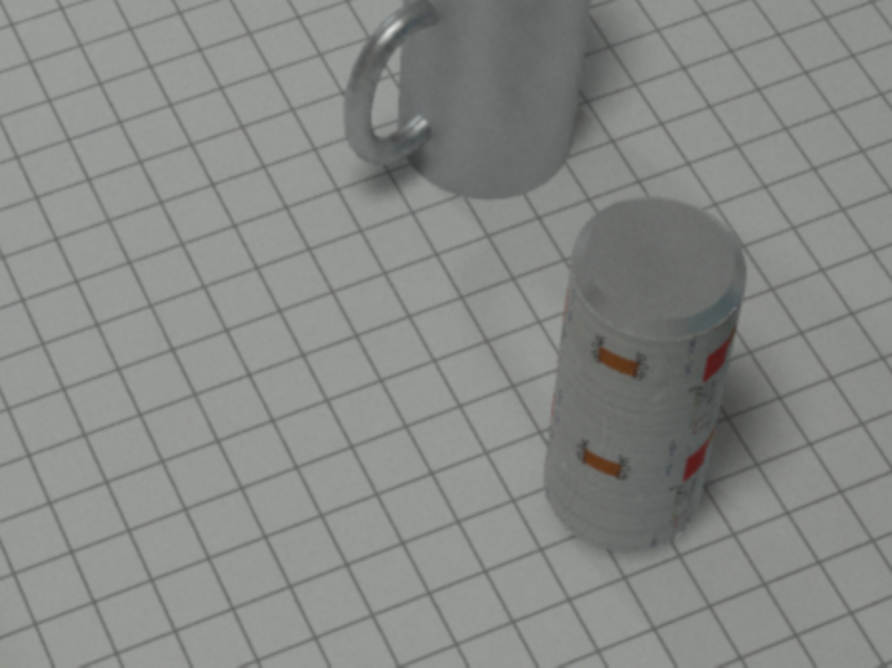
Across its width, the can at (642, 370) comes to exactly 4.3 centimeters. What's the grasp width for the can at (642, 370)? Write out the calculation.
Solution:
Actual size = 4.3 cm (given)
So the width is 4.3 cm.
